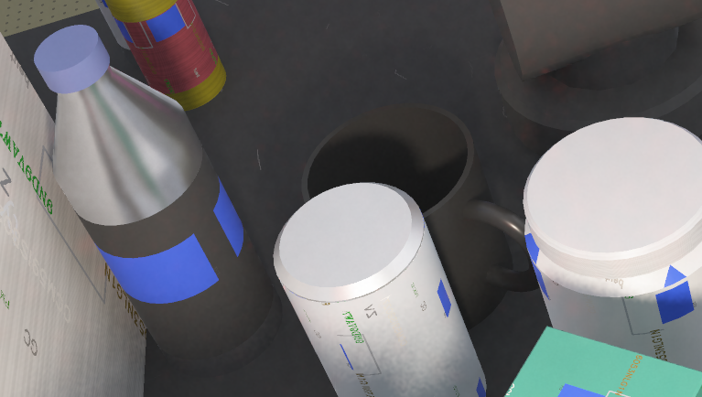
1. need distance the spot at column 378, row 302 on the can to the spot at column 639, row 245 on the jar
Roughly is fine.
about 11 cm
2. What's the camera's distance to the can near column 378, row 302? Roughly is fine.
about 63 cm
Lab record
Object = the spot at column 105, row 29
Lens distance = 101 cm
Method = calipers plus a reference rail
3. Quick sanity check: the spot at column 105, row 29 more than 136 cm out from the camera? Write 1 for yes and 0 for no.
0
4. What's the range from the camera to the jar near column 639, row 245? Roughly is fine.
about 57 cm
